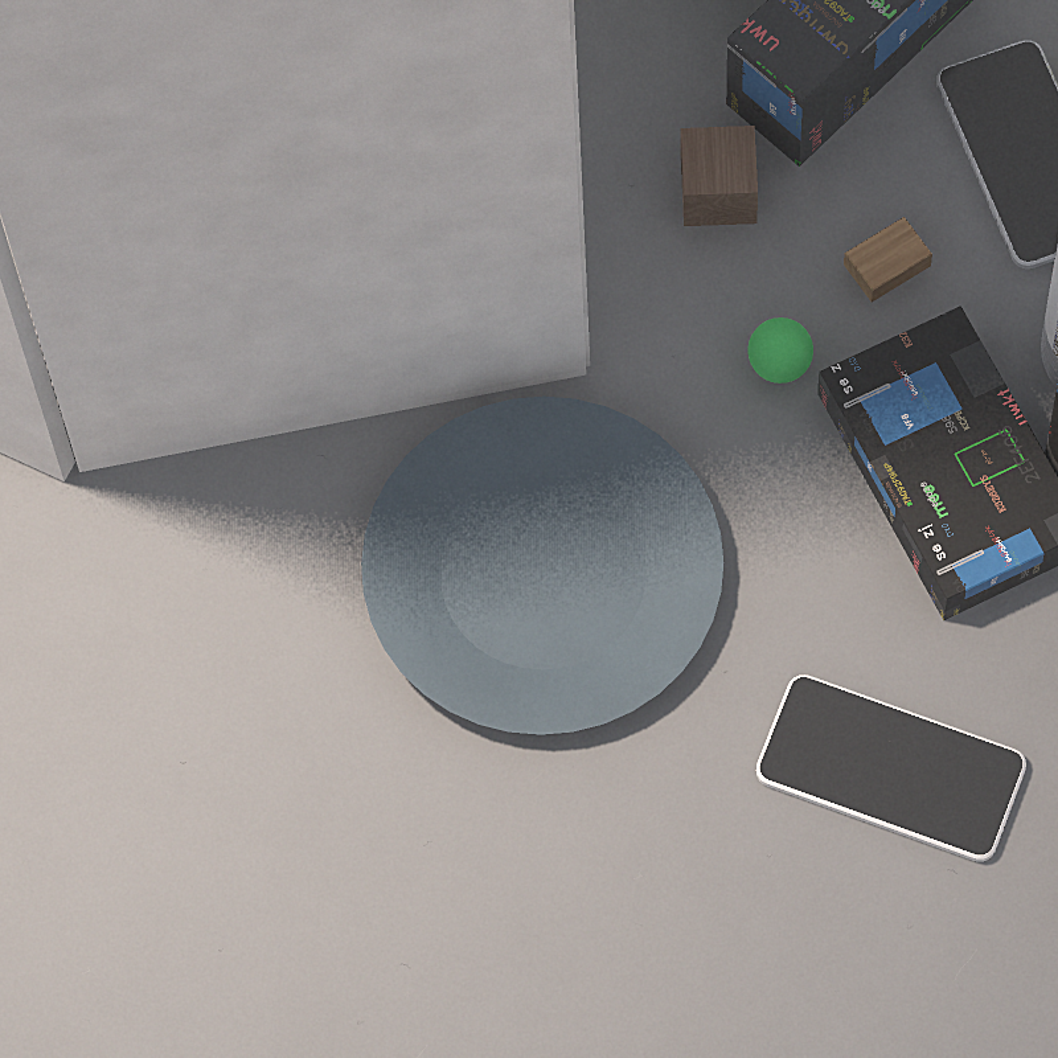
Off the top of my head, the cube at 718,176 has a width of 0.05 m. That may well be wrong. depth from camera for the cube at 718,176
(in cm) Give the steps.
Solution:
True size ≈ 4.5 cm
Edges: (681, 177), (755, 174)
Apparent size = sqrt((755 - 681)^2 + (177 - 174)^2) = 74 px
Focal length ≈ 4930 px
Distance from the camera = focal length * true size / apparent size = 4930 * 4.5 / 74 = 299.8 cm
